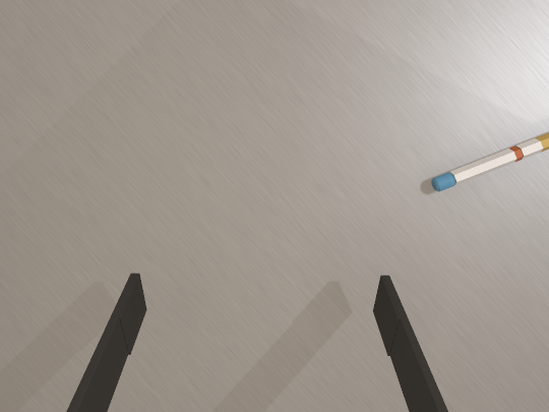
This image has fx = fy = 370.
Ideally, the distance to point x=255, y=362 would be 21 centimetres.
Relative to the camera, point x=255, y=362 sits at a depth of 19.2 centimetres.
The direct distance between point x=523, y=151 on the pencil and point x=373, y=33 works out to 8.7 centimetres.
